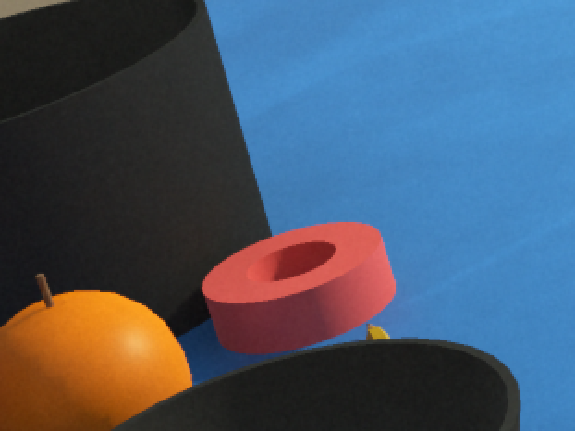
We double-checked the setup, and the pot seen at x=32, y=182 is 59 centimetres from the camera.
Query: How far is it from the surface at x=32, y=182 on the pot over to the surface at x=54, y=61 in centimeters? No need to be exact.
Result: About 13 centimetres
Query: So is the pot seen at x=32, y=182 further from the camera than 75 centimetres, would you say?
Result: No
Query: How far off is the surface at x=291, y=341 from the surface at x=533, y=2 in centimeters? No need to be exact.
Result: About 29 centimetres
